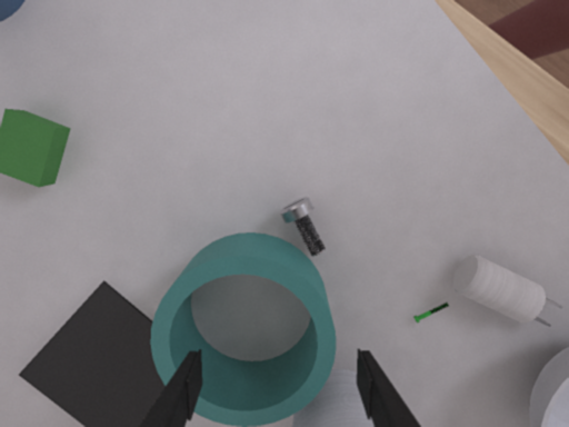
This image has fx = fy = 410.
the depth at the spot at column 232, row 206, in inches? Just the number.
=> 9.5
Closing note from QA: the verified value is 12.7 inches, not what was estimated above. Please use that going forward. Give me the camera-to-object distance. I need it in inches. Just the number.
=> 12.7
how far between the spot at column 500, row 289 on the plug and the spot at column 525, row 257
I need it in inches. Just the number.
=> 1.9
